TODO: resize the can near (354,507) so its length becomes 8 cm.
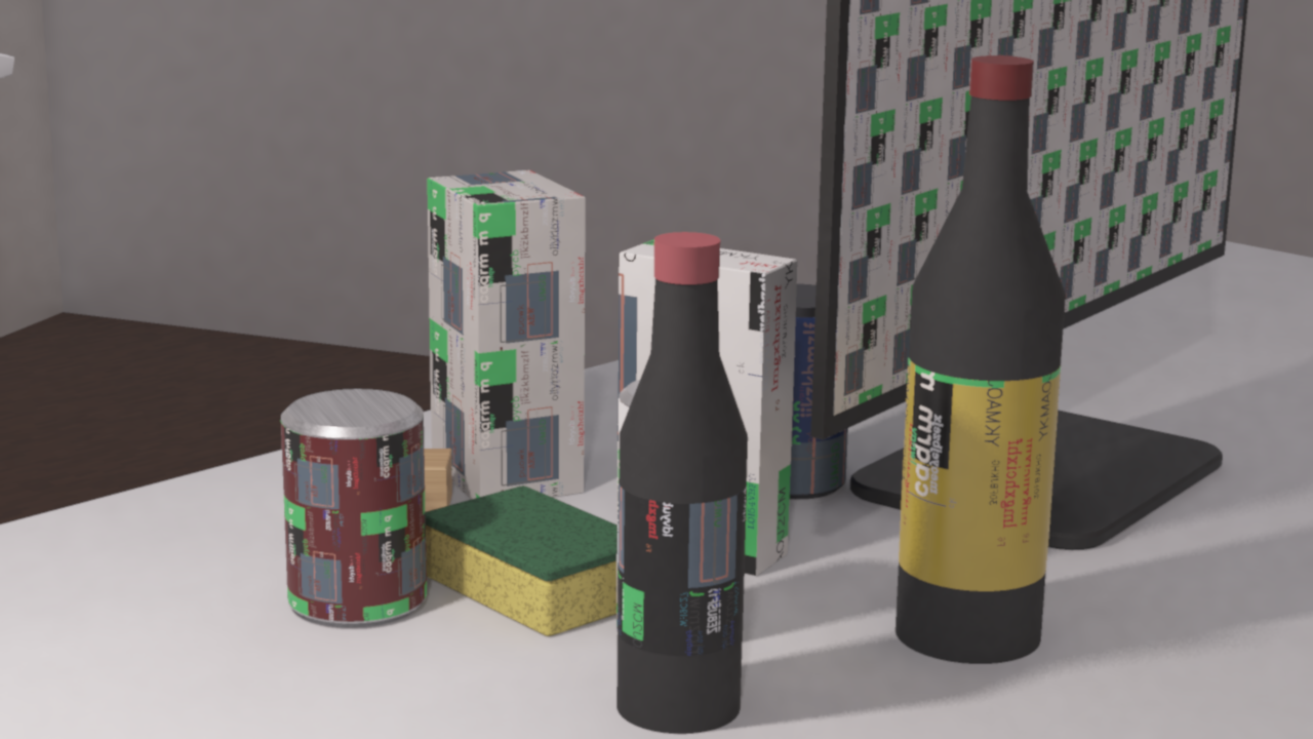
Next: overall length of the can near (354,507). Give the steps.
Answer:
Depth ≈ 112.1 cm
Edges: (351, 389), (356, 626)
Size in pixels = √((356 − 351)² + (626 − 389)²) = 237 px
Focal length ≈ 2130 px
Actual size = depth × size in pixels ÷ focal length = 112.1 × 237 ÷ 2130 = 12.5 cm
